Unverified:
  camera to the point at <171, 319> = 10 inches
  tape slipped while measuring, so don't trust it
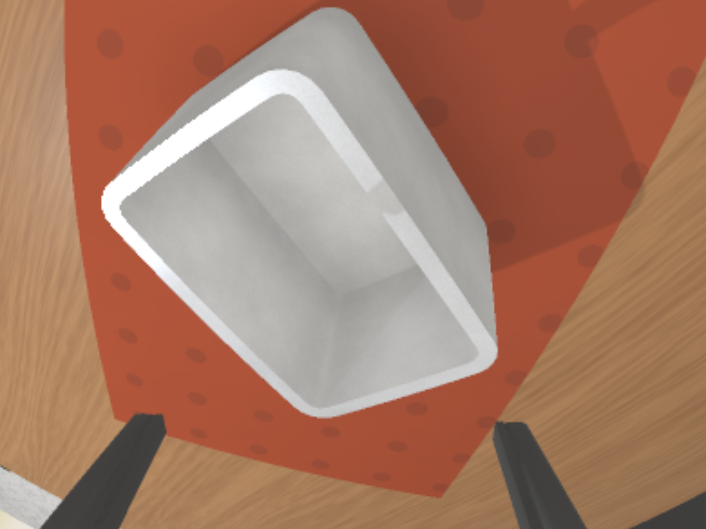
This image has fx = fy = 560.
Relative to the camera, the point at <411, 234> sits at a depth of 6.5 inches.
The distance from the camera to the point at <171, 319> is 12.6 inches.
